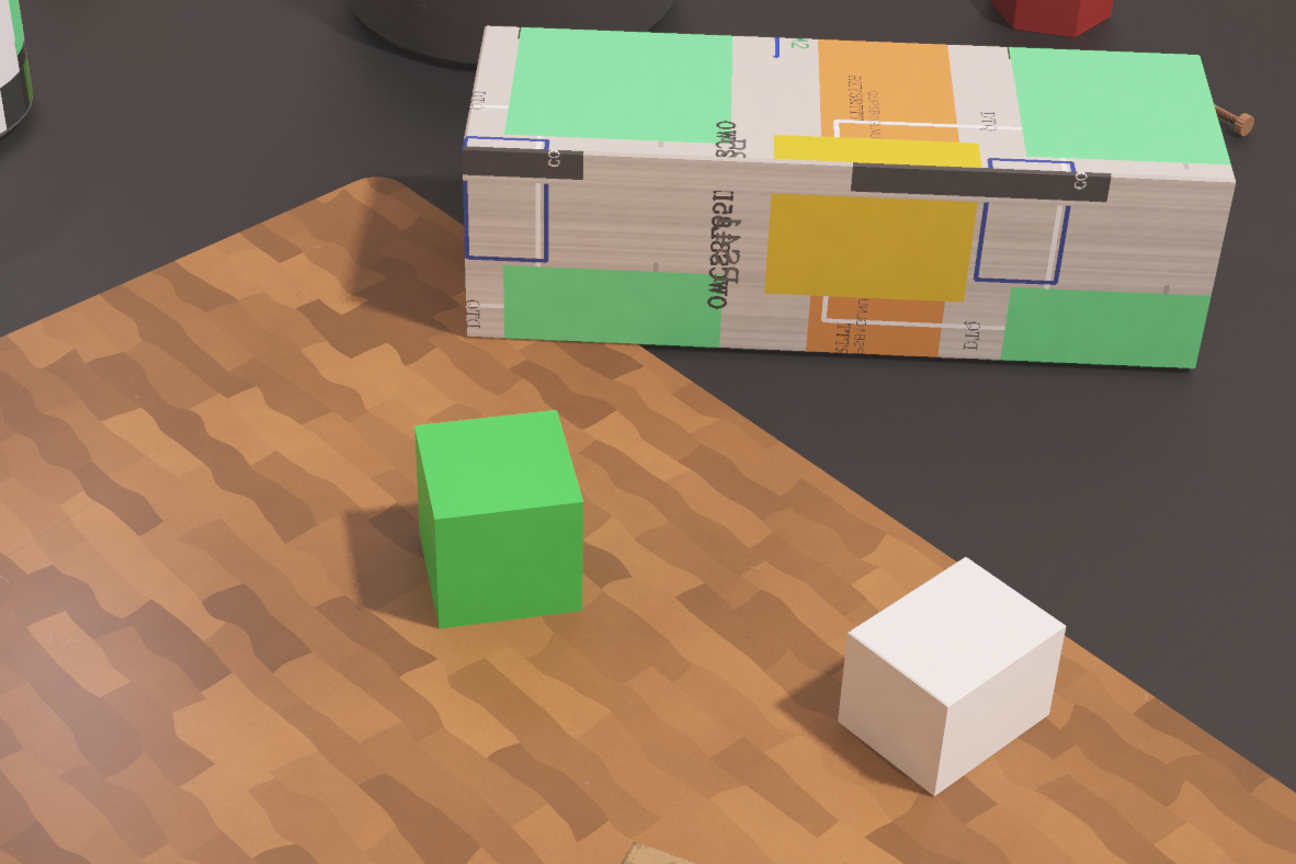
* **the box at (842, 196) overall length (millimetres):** 214
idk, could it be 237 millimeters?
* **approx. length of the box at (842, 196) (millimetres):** 214
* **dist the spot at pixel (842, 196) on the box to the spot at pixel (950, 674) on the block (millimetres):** 166
